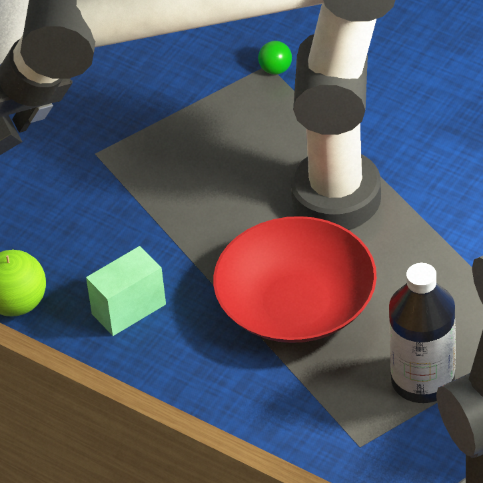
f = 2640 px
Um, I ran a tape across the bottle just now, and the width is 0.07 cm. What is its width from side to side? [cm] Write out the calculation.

0.07 cm can't be right, so I'll go by the picture.
Distance from the camera ≈ 271.4 cm
Endpoints: (390, 333), (454, 333)
Apparent size = 454 - 390 = 64 px
Actual size = distance from the camera × apparent size / focal length = 271.4 × 64 / 2640 = 6.6 cm
